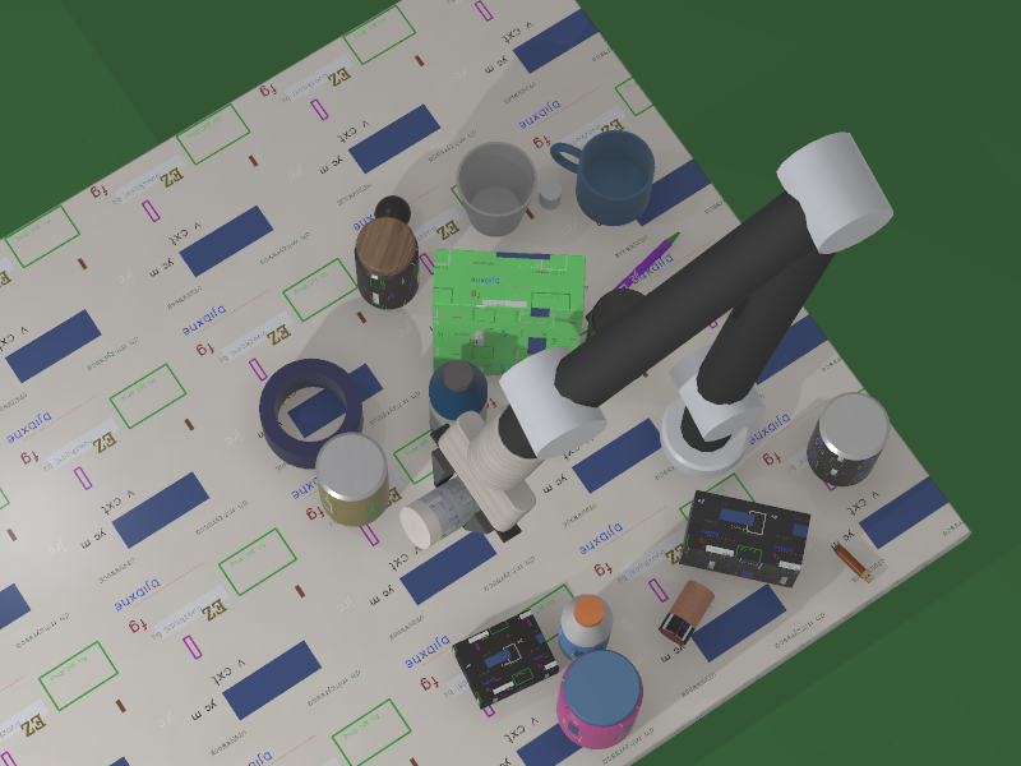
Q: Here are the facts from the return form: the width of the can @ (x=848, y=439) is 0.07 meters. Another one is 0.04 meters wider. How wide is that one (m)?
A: 0.11 meters
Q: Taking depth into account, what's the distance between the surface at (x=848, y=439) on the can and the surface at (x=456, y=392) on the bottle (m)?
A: Around 0.4 meters
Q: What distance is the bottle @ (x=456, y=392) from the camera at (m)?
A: Around 2.73 meters
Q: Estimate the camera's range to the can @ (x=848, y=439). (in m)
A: Around 2.76 meters
